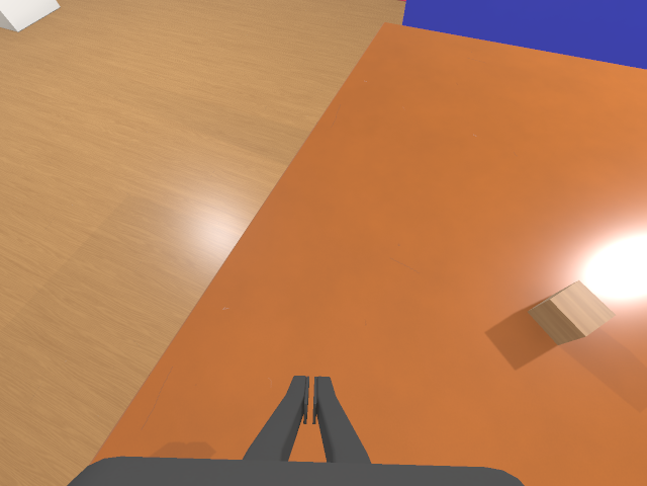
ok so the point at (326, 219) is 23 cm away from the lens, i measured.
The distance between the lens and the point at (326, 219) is 23 cm.
